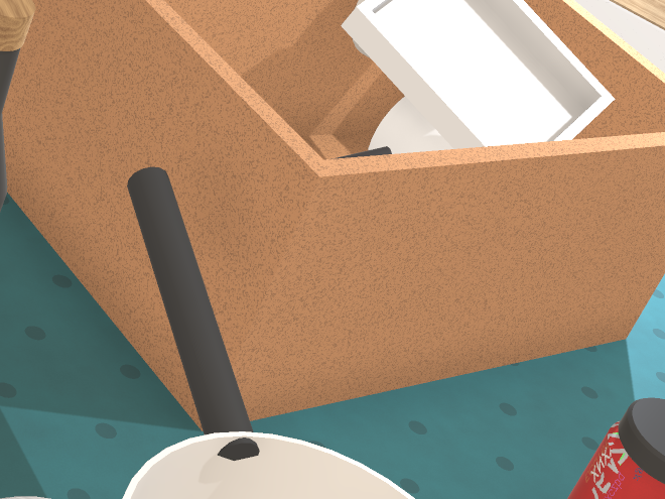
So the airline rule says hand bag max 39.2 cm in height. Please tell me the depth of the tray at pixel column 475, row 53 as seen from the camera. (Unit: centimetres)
Approximately 111 cm.
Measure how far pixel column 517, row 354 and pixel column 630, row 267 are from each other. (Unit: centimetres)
About 9.6 cm apart.
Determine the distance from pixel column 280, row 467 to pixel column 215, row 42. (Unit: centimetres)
The distance is about 40.2 cm.
